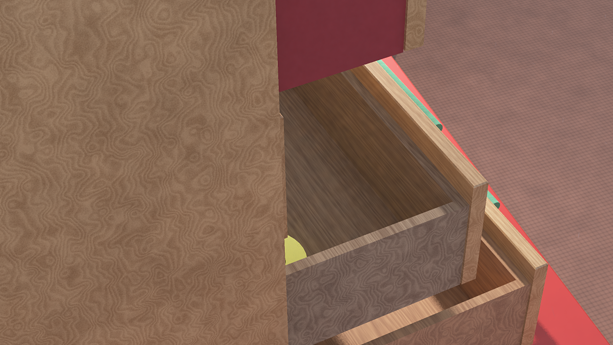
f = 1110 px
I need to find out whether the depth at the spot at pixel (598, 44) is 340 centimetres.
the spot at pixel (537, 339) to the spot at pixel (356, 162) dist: 22 centimetres.
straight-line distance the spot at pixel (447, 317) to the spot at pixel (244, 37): 36 centimetres.
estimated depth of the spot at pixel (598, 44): 260 centimetres.
